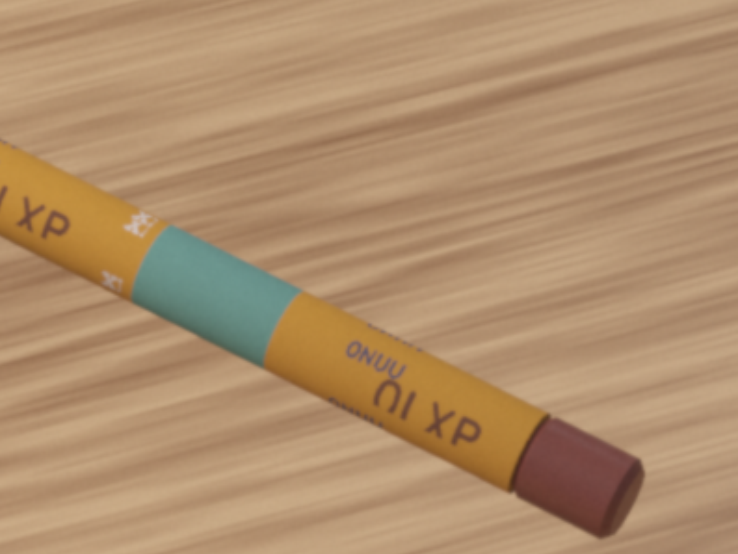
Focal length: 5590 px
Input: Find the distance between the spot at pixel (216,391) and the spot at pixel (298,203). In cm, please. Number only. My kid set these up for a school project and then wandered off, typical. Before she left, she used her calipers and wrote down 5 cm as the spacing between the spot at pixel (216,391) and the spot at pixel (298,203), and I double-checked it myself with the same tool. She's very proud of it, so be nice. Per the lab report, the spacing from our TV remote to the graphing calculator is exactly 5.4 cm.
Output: 5
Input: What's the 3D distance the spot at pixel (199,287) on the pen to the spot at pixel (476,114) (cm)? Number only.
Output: 27.1
